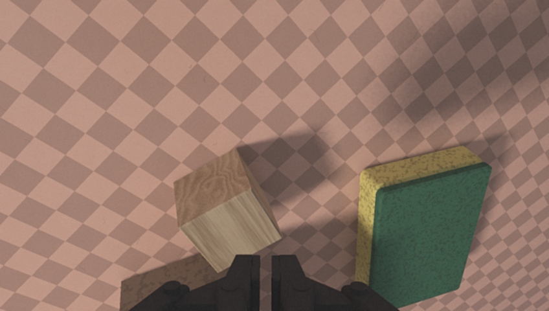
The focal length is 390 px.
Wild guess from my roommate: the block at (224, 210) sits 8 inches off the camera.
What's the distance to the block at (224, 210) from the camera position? 6 inches
